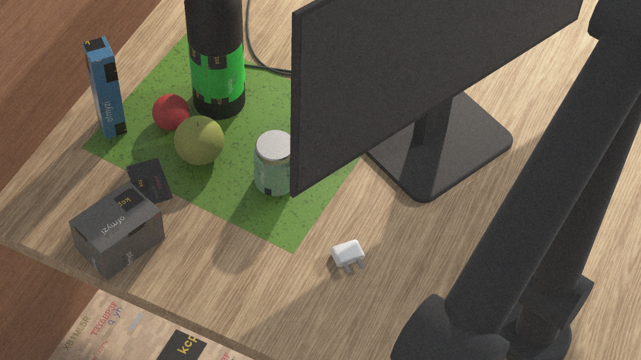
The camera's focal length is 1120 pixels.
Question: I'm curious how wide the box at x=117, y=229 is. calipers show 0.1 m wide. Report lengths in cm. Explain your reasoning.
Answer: Real size ~ 10.0 cm (your figure)
No estimate is needed, so the answer is 10.0 cm.
